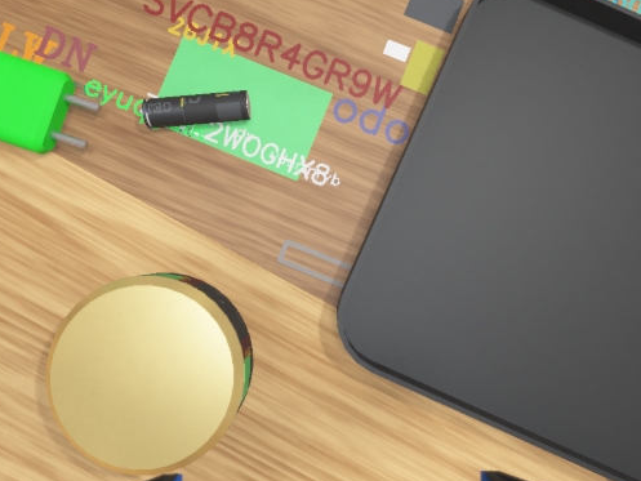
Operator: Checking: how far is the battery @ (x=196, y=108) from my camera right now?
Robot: 24.2 cm
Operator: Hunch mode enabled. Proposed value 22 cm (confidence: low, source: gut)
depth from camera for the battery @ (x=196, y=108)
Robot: 24.2 cm
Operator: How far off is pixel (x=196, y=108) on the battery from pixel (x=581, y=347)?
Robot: 21.9 cm
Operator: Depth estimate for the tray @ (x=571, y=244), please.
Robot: 24.8 cm
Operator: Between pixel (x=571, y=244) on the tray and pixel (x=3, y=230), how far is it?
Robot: 28.1 cm
